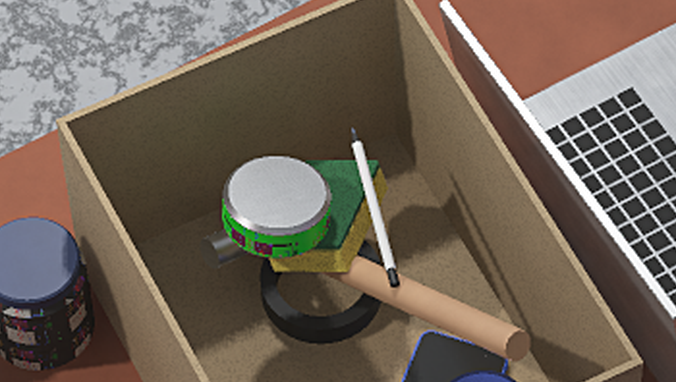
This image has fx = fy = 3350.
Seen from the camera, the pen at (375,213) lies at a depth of 2.6m.
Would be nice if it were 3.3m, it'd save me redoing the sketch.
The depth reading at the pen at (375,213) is 2.6m.
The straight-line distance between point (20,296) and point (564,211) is 0.4m.
